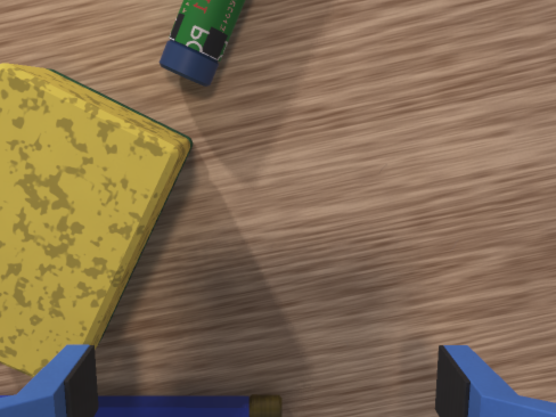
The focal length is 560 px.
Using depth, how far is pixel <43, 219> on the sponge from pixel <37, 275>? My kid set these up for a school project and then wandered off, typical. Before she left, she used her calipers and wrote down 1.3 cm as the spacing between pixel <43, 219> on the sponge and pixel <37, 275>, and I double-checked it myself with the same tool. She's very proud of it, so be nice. 1.3 cm
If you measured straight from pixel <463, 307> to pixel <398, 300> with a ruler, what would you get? I get 1.8 cm.
